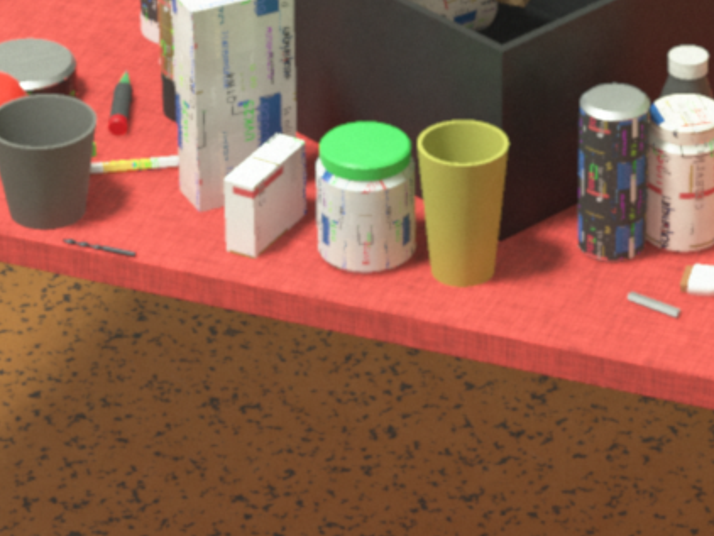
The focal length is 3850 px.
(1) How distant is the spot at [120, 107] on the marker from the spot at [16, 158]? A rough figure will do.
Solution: approximately 20 cm
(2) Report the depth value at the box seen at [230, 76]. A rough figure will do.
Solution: approximately 301 cm
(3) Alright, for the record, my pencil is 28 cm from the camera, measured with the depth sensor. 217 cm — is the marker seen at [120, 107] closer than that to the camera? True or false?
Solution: false
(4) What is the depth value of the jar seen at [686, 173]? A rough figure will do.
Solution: approximately 296 cm
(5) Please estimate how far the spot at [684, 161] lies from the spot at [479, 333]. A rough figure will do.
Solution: approximately 21 cm
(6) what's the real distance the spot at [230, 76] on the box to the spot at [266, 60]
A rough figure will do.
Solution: approximately 3 cm
